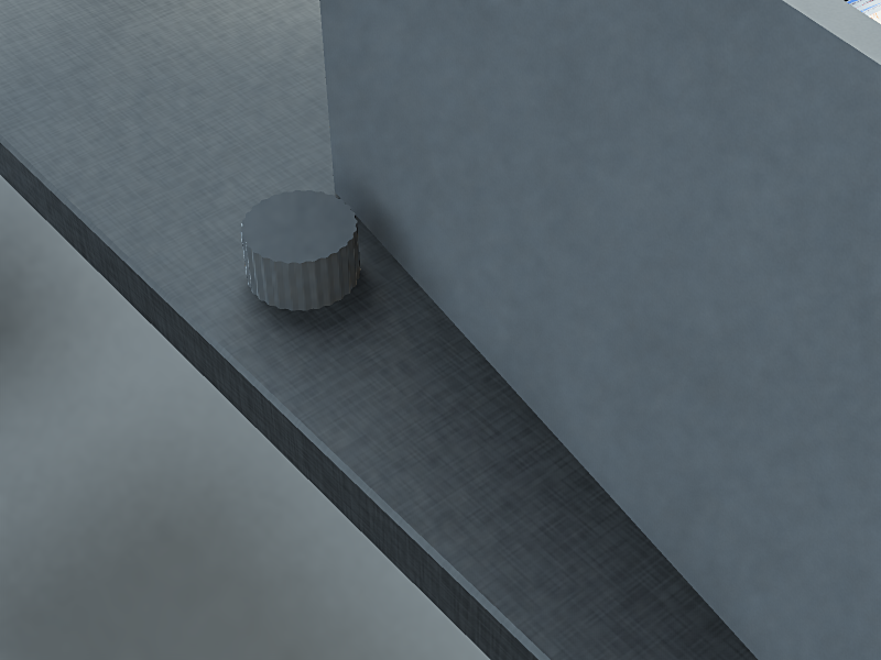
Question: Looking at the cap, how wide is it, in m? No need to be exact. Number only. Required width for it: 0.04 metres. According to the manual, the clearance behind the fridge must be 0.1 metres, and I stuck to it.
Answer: 0.05

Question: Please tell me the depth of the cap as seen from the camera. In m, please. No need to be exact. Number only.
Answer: 0.58

